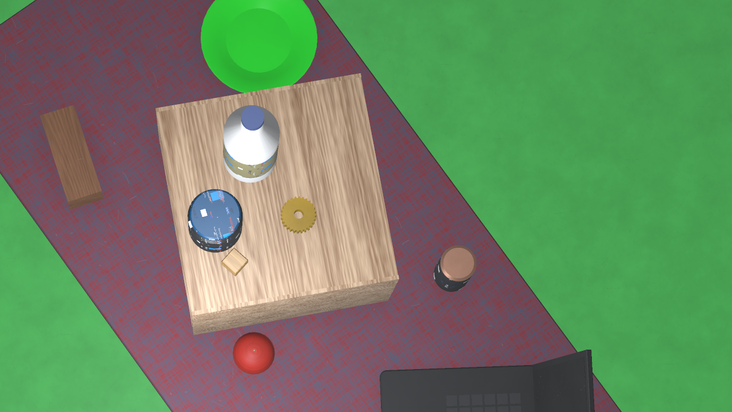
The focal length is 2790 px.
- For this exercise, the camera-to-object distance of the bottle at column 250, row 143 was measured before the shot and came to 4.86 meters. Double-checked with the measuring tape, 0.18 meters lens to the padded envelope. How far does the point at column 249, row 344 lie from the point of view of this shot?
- Around 5.36 meters
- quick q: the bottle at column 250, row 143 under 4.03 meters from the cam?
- No
